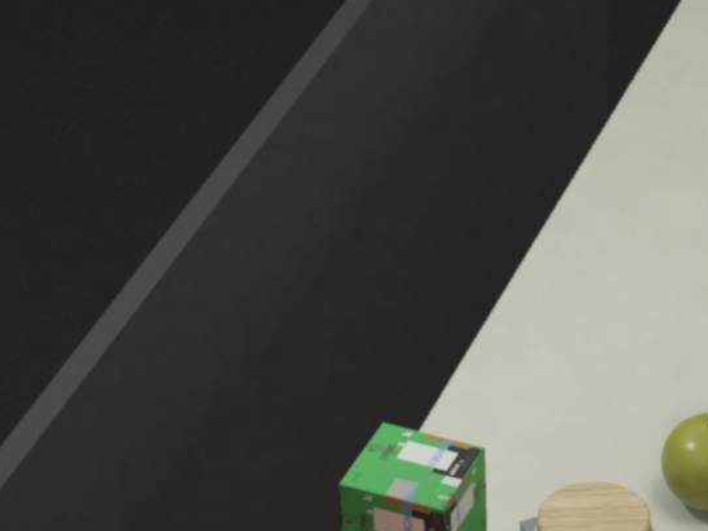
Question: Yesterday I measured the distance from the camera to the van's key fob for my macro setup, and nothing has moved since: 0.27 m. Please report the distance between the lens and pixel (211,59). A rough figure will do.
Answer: Roughly 4.4 m.

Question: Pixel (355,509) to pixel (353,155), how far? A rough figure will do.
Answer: Just about 0.6 m.

